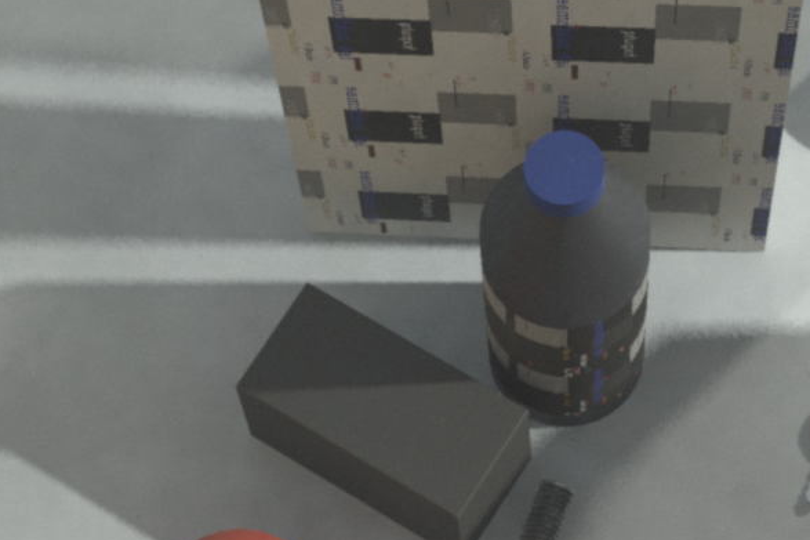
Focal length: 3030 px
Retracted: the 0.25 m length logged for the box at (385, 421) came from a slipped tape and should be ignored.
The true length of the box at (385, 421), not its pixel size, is 0.12 m.
